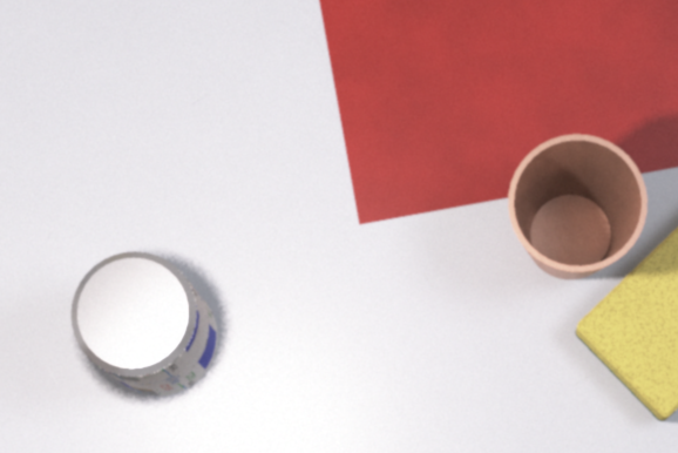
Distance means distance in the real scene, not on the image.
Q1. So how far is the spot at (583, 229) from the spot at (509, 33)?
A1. 0.4 feet.

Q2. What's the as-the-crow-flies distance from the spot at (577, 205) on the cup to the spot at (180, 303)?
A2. 0.8 feet.

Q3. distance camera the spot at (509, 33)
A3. 5 feet.

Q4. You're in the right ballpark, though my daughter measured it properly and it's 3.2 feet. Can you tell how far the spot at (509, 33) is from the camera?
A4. 3.2 feet.

